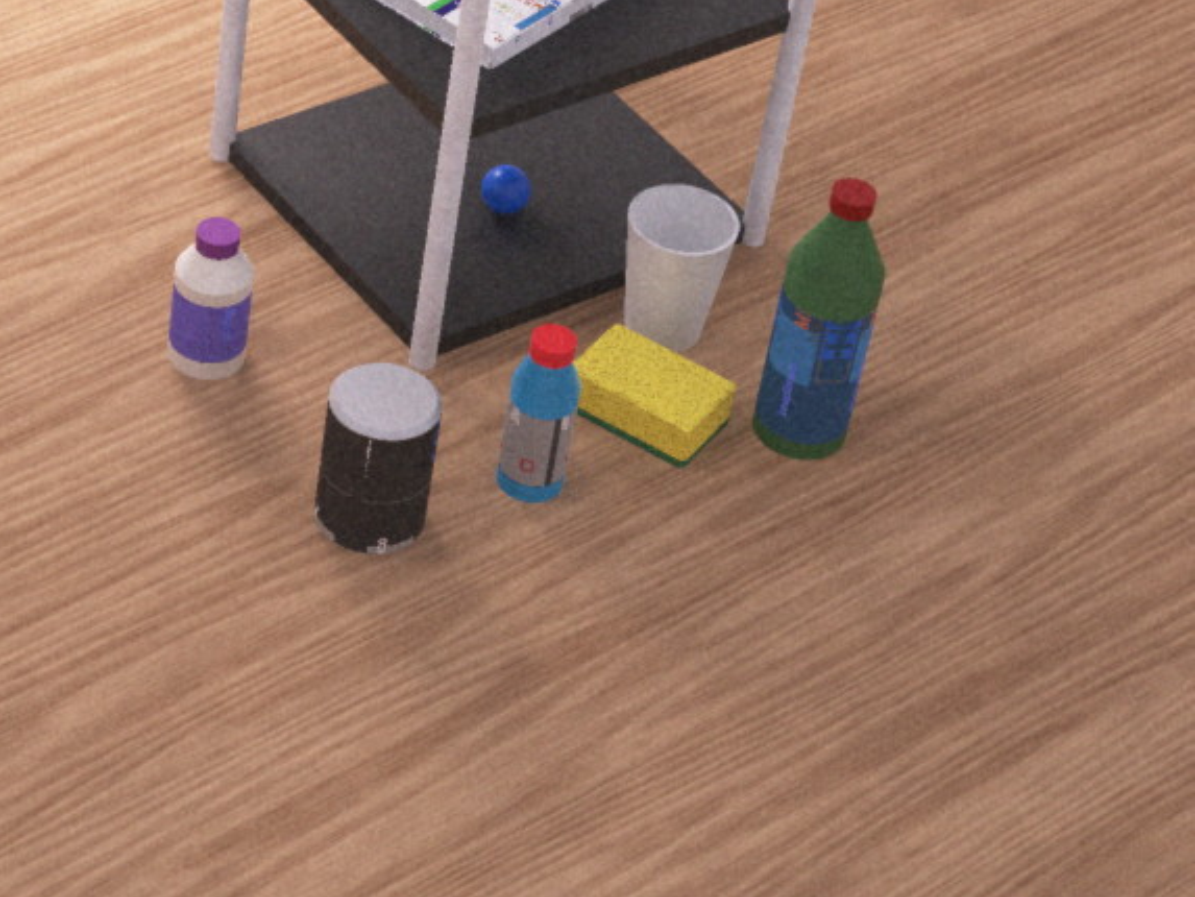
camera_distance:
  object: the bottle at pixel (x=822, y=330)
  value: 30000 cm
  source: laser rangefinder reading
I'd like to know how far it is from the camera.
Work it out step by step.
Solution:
30000 cm can't be right, so I'll go by the picture.
Physical size: about 6.3 cm
Opposite edges: (778, 307), (870, 329)
Size in the image = sqrt((870 - 778)^2 + (329 - 307)^2) = 95 px
Focal length: about 3880 px
Depth = focal length * physical size / size in the image = 3880 * 6.3 / 95 = 257.3 cm
